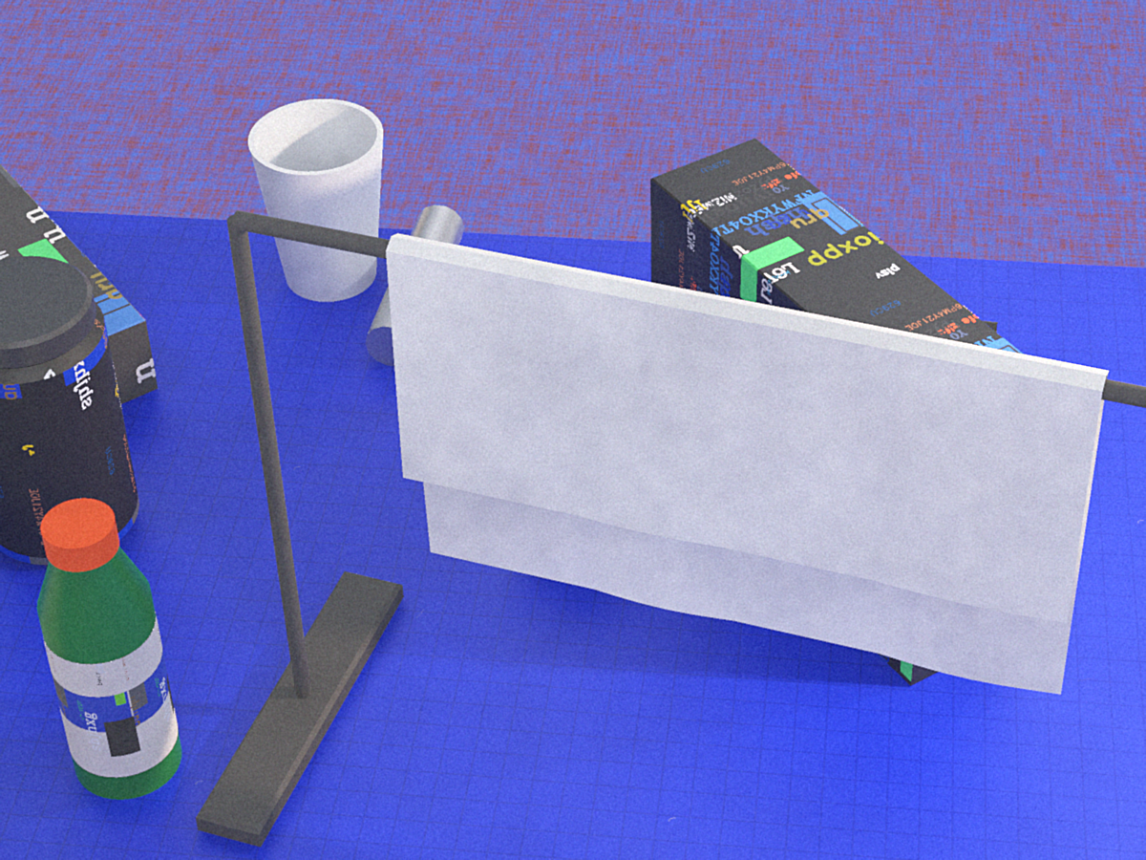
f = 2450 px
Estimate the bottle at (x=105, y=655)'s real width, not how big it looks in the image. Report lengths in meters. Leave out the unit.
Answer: 0.046
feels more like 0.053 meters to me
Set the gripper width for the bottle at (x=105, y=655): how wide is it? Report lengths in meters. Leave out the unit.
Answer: 0.046
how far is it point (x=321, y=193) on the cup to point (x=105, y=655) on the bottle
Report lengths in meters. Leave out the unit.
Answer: 0.35
